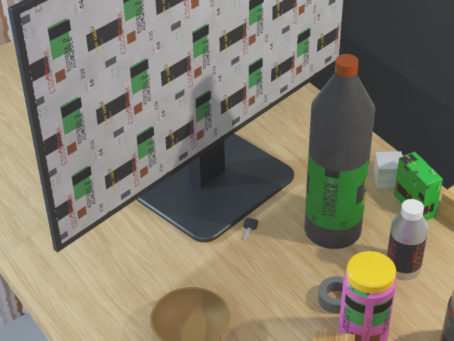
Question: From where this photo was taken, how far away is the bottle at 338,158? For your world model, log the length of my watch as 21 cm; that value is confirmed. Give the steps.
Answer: Real span ≈ 8.6 cm
Endpoints: (308, 148), (370, 154)
Apparent span = √((370 − 308)² + (154 − 148)²) = 62 px
Focal length ≈ 960 px
Distance = focal length × real span ÷ apparent span = 960 × 8.6 ÷ 62 = 133.2 cm
